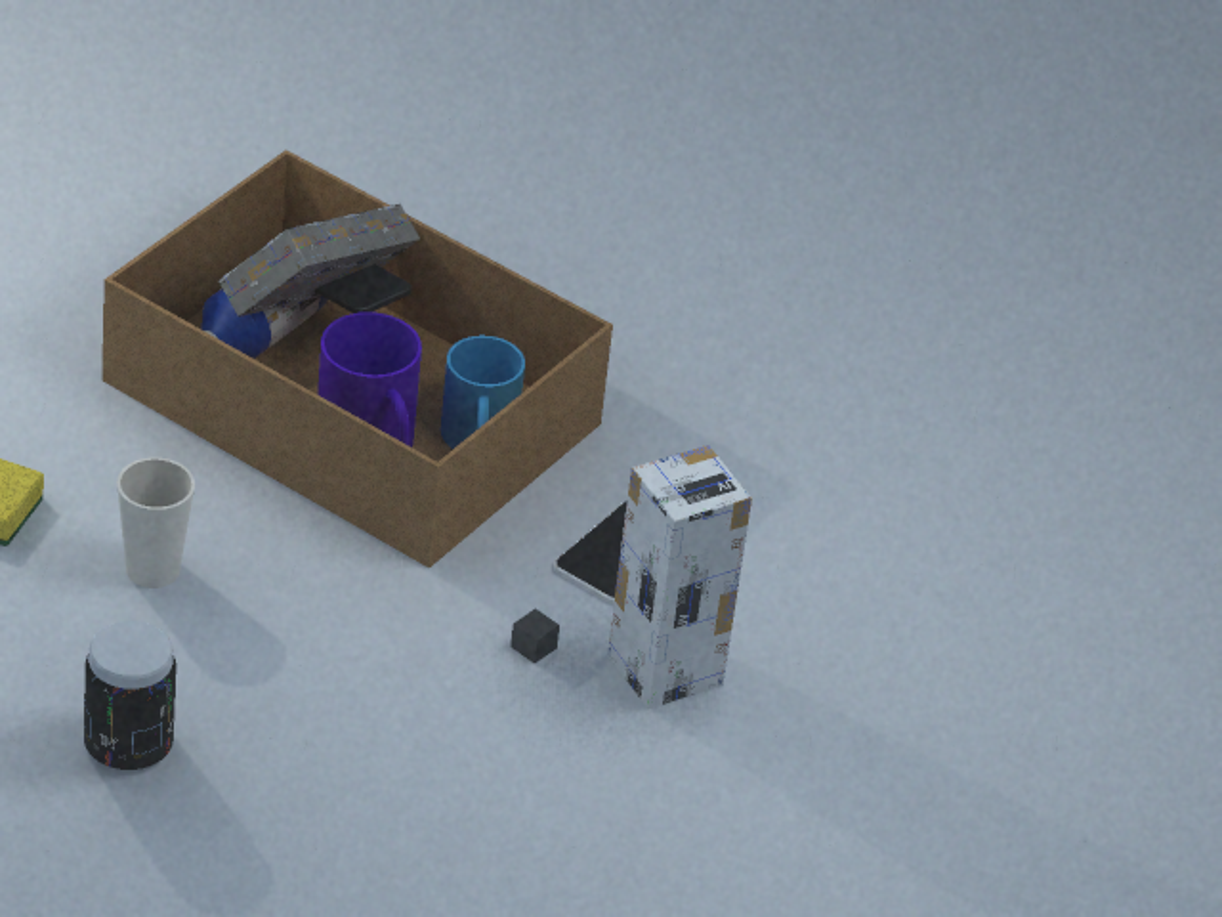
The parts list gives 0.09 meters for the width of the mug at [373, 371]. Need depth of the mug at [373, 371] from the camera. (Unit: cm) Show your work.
Actual span ≈ 9.0 cm (as stated)
Edge pixels: (320, 373), (417, 381)
Apparent span = sqrt((417 - 320)^2 + (381 - 373)^2) = 97 px
Focal length ≈ 4420 px
Distance from the camera = focal length * actual span / apparent span = 4420 * 9.0 / 97 = 410.1 cm
